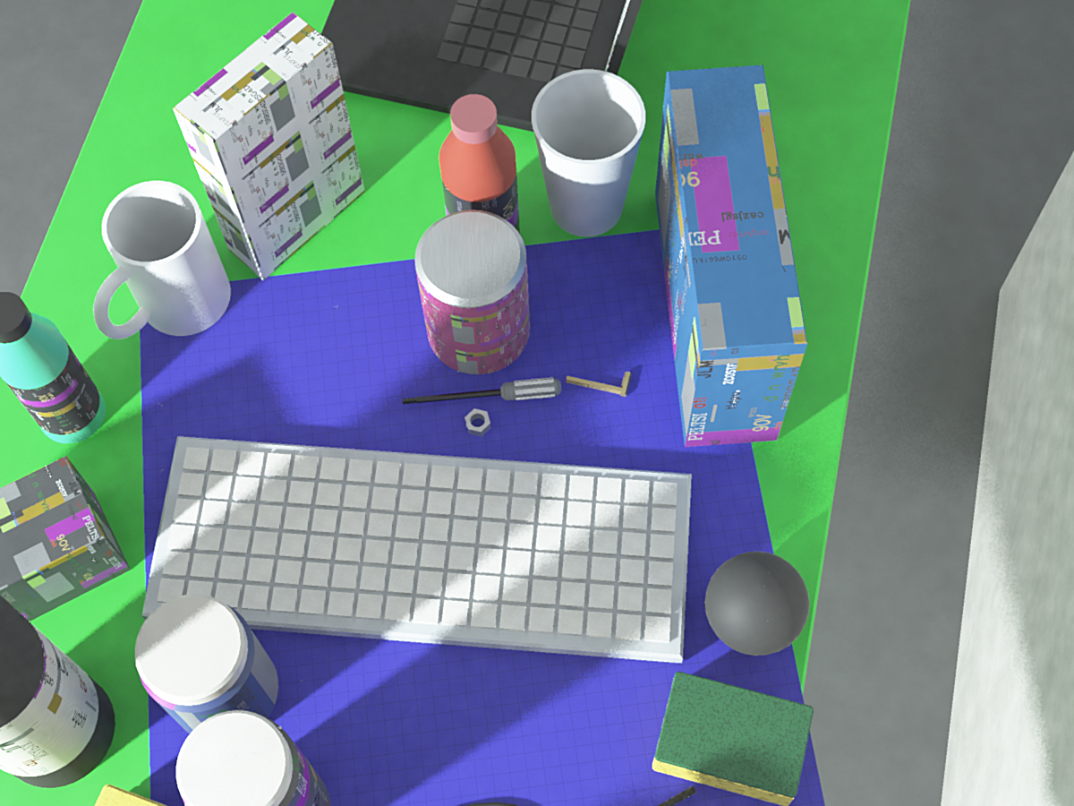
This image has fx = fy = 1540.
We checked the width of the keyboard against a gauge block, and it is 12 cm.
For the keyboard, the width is 12 cm.
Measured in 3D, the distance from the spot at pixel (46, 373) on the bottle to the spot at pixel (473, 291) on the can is 26 cm.
